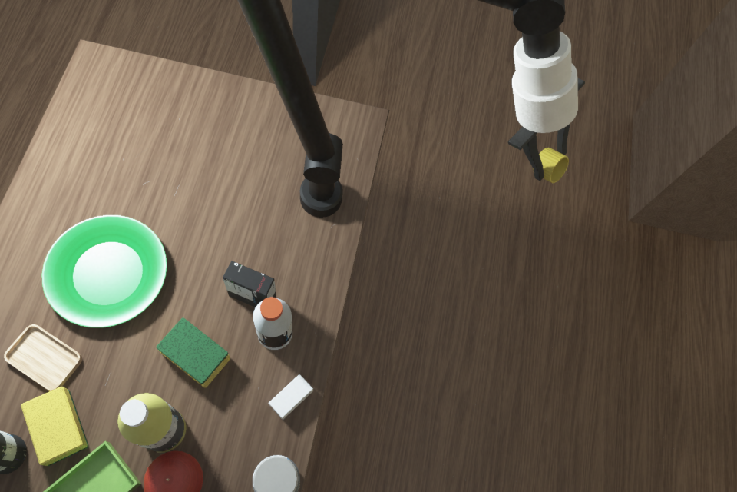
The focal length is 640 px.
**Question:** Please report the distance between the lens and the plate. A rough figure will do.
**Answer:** 100 centimeters.

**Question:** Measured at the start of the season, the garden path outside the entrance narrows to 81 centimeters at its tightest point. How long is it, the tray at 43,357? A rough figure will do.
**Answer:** 10 centimeters.

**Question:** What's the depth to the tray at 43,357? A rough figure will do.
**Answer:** 94 centimeters.

